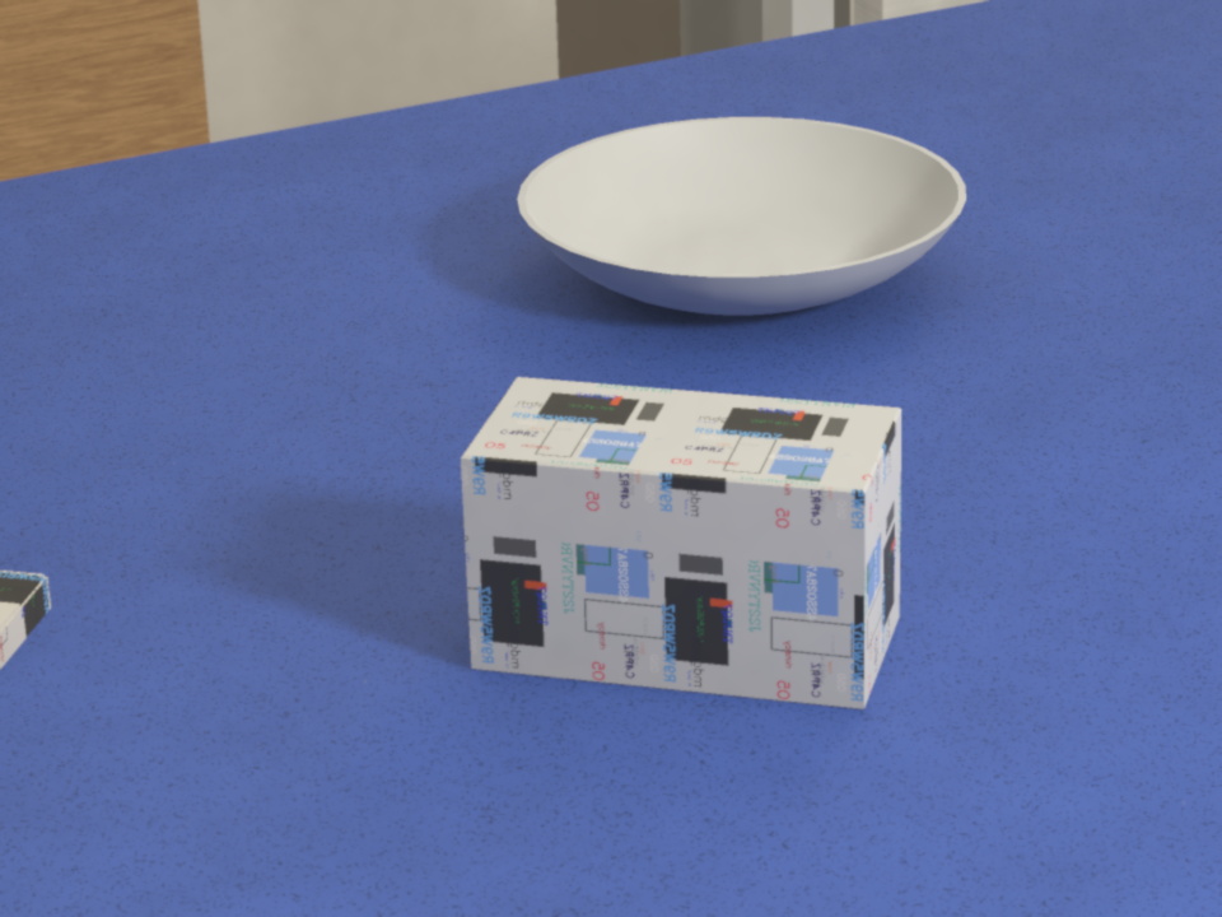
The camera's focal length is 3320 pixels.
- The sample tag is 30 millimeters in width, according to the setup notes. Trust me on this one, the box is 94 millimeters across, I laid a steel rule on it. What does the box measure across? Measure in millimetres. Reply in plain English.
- 94 millimeters wide.
